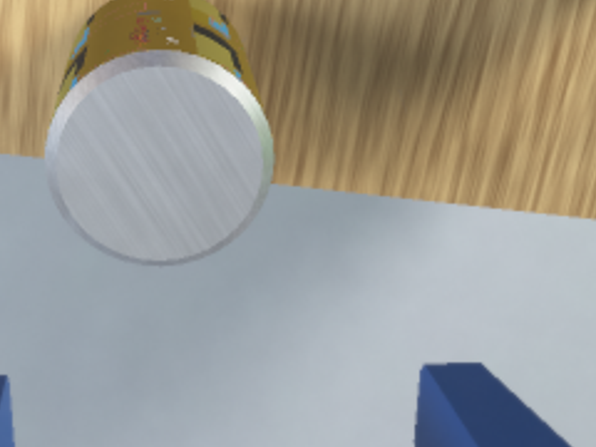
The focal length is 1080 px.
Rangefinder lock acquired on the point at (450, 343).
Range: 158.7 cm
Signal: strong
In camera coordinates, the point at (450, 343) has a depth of 158.7 cm.
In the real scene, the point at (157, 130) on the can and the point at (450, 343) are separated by 123.5 cm, point to point.
